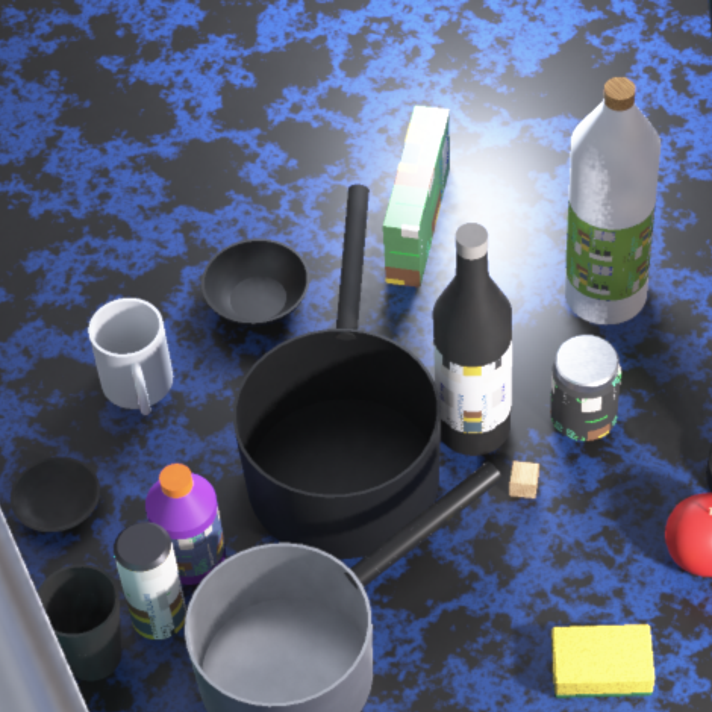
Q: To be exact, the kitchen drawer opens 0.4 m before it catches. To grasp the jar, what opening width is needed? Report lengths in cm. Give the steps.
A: Distance from the camera ≈ 213.3 cm
Edges: (552, 386), (619, 389)
Size in the image = √((619 - 552)² + (389 - 386)²) = 67 px
Focal length ≈ 2160 px
Physical size = distance from the camera × size in the image / focal length = 213.3 × 67 / 2160 = 6.6 cm
